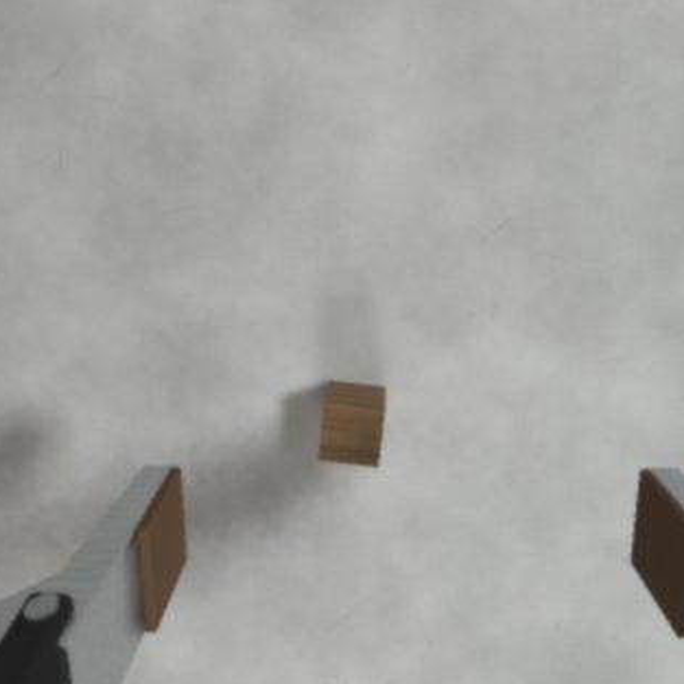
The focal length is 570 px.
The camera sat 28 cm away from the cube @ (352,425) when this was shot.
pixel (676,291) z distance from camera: 27.8 cm
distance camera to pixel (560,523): 32 cm
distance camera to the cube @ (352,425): 28 cm
